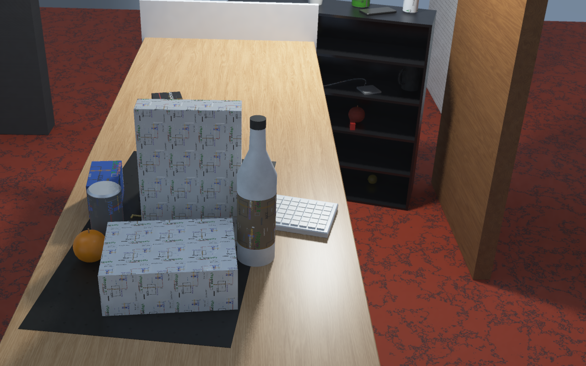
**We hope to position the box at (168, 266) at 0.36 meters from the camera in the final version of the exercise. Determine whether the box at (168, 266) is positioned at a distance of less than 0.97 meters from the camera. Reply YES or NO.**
NO

